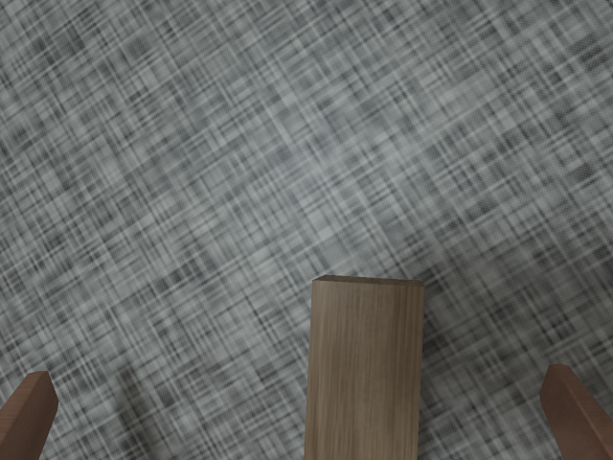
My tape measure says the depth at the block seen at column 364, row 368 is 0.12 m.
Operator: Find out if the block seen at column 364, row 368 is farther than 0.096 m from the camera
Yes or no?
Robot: Yes.
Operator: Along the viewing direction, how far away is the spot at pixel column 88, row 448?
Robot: The camera is 0.152 m from the spot at pixel column 88, row 448.
